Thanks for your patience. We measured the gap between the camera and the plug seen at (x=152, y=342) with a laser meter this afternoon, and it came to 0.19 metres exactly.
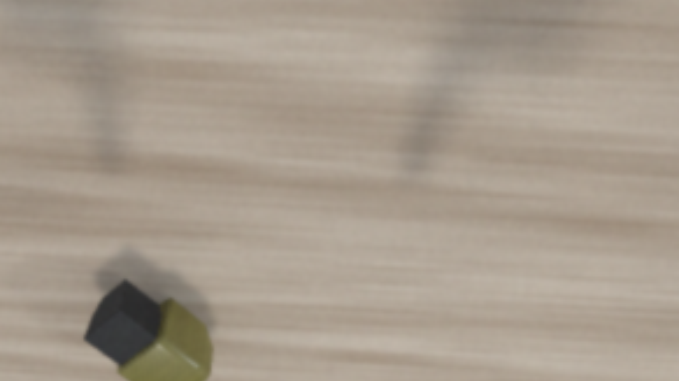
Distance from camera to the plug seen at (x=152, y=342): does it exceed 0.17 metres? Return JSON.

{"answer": true}

